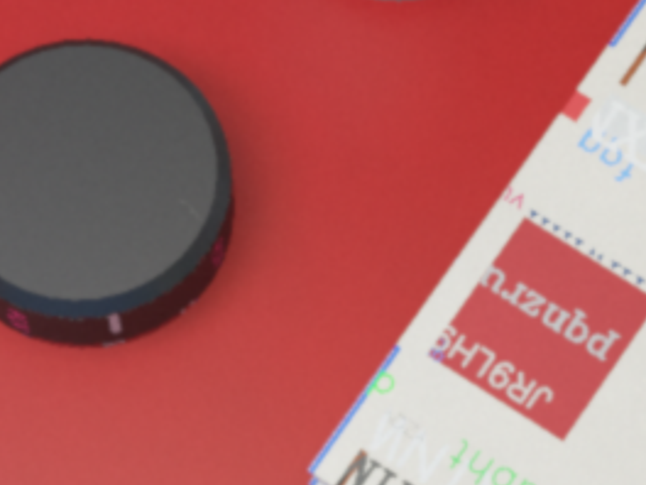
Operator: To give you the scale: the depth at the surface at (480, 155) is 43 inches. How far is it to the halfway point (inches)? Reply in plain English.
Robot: That would be 21.5 inches.
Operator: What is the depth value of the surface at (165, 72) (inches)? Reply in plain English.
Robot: The depth is 41.9 inches.
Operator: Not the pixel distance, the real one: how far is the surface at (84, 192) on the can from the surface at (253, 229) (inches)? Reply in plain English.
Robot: Straight line: 2.3 inches.
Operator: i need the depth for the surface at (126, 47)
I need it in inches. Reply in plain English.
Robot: The depth is 42.1 inches.
